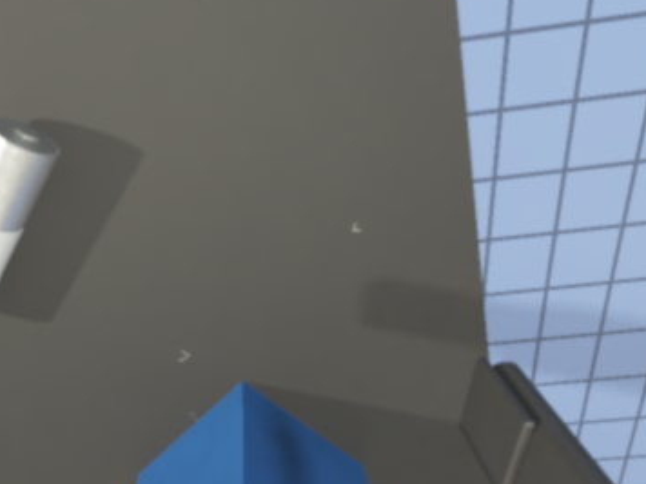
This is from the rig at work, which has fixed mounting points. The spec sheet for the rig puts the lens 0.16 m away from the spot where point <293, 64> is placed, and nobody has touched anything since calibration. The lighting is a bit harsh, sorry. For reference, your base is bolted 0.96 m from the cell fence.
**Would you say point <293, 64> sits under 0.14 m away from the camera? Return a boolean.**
false

